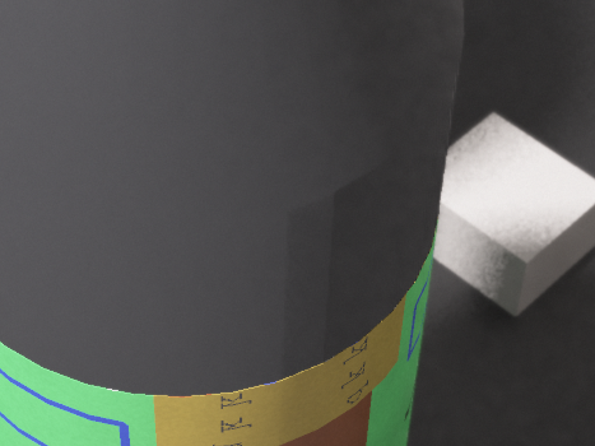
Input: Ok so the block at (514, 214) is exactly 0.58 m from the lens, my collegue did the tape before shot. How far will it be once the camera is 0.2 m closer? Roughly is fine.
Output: 0.38 m
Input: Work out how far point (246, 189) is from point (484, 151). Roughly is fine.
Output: 0.33 m
